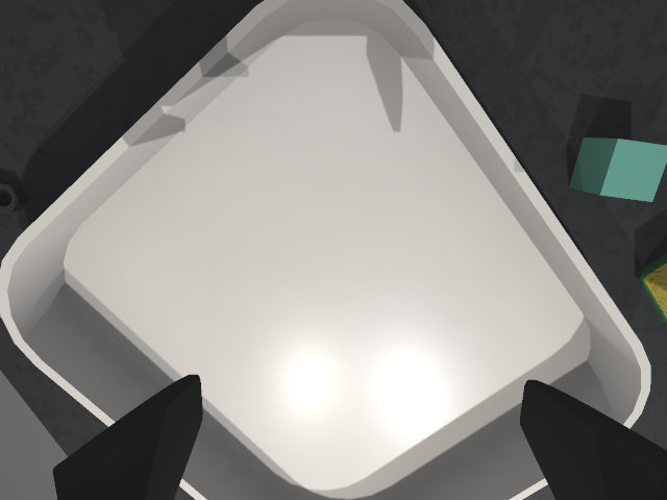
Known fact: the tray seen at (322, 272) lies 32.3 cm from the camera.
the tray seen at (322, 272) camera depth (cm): 32.3
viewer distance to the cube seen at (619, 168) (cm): 26.9
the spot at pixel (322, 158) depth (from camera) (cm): 29.8
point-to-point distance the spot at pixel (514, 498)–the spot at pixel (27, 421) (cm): 155.9
